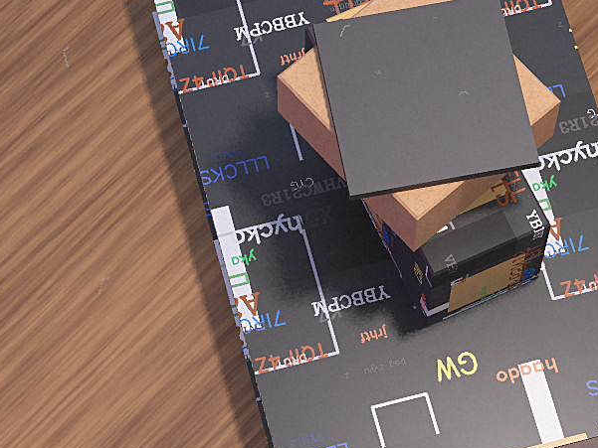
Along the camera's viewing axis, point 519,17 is 34 inches out.
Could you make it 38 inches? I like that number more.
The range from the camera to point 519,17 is 34 inches.
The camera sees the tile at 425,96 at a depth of 30 inches.
